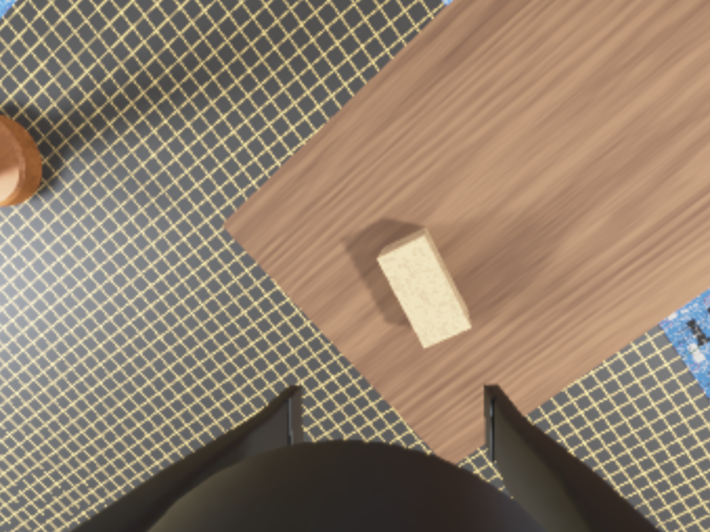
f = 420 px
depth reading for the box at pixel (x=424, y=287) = 35.7 centimeters
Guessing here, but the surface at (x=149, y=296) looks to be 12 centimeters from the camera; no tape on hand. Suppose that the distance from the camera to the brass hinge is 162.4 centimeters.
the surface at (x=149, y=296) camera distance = 46.9 centimeters
